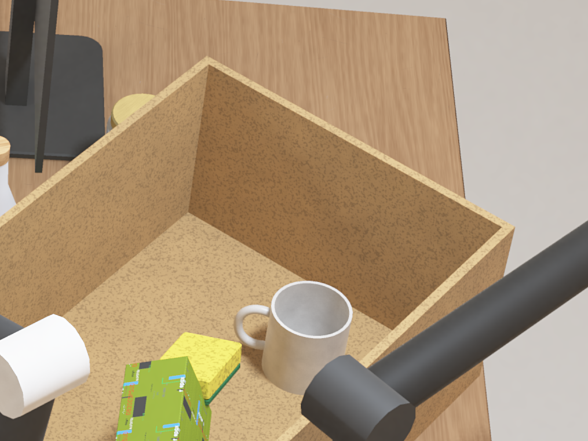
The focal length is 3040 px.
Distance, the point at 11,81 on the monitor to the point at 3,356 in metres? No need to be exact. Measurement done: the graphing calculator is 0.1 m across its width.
1.2 m

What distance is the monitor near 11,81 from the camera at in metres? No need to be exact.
3.5 m

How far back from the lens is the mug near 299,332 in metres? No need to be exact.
3.3 m

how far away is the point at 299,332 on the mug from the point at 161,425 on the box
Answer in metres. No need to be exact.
0.4 m

